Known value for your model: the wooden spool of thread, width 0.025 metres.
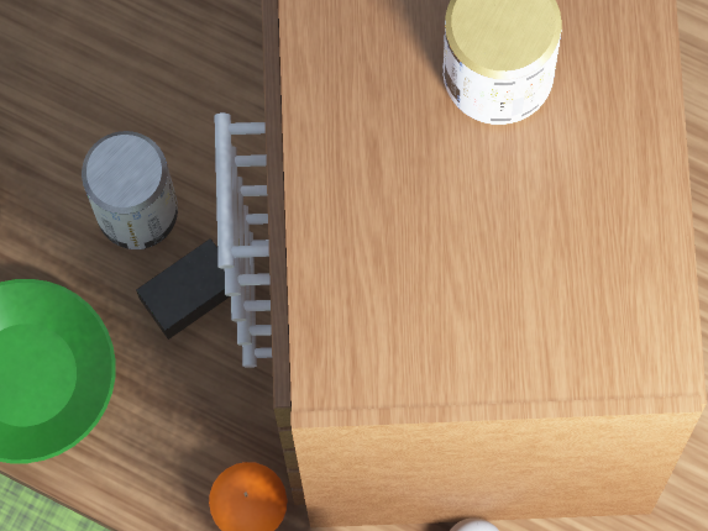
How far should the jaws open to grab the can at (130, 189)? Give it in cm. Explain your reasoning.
Depth ≈ 229.2 cm
Edge pixels: (92, 204), (169, 175)
Size in pixels = √((169 − 92)² + (204 − 175)²) = 82 px
Focal length ≈ 3000 px
Physical size = depth × size in pixels / focal length = 229.2 × 82 / 3000 = 6.3 cm
